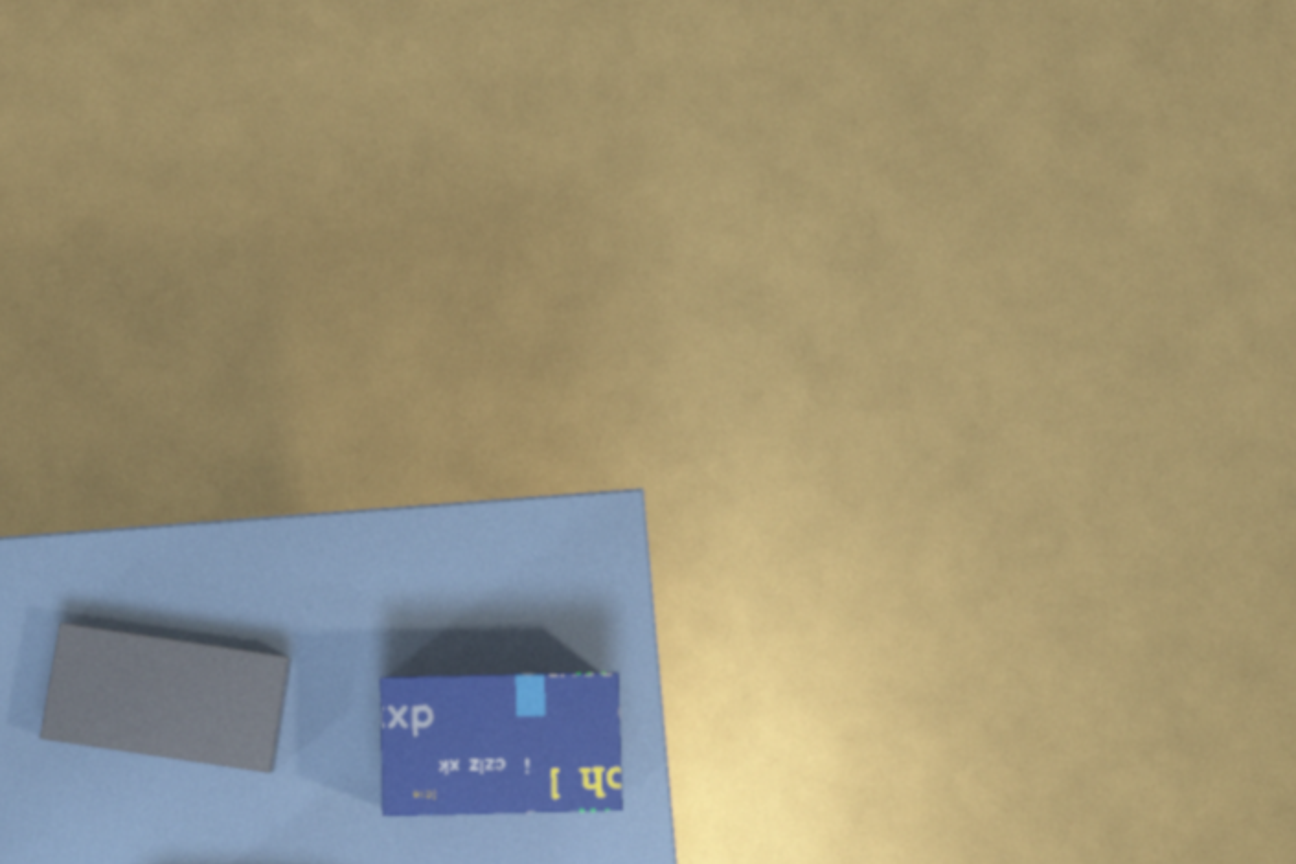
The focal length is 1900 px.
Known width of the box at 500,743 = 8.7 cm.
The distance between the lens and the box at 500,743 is 120.6 cm.
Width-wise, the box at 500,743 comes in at 8.7 cm.
